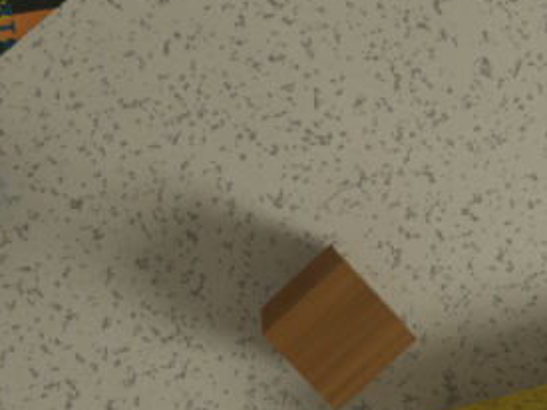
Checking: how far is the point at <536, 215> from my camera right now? about 22.4 cm
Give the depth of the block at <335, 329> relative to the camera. about 19.3 cm
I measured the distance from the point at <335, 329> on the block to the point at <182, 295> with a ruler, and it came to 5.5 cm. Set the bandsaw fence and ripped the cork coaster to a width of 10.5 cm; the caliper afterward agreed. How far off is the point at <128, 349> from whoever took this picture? about 22.3 cm
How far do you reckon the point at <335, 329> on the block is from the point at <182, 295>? 5.5 cm
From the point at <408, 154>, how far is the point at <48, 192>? about 11.4 cm
